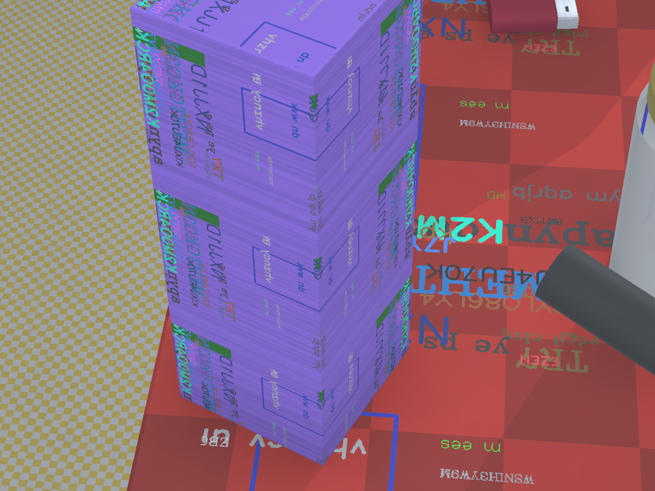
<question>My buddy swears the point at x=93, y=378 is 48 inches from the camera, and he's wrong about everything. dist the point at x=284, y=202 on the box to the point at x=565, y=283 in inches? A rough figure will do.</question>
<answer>Roughly 4 inches.</answer>
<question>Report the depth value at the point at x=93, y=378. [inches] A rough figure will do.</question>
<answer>Roughly 65 inches.</answer>
